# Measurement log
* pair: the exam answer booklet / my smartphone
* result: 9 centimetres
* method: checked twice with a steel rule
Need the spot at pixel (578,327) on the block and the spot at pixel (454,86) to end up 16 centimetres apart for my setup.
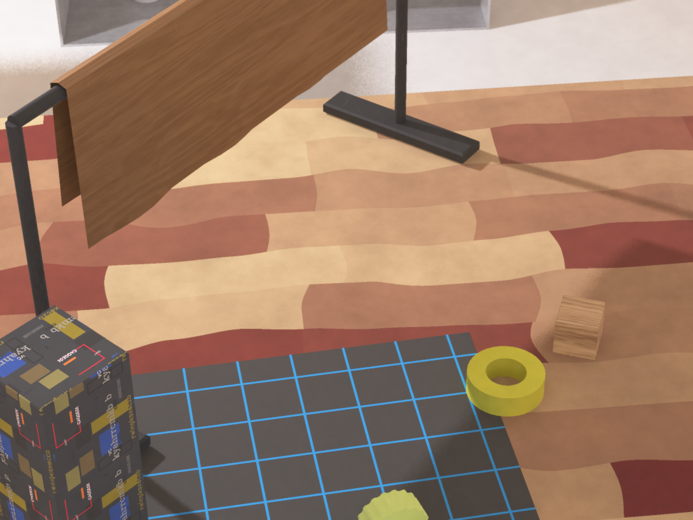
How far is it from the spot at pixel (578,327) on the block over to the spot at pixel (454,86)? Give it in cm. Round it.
The distance is about 174 centimetres.
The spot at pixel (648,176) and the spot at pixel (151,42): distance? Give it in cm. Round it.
Close to 54 centimetres.
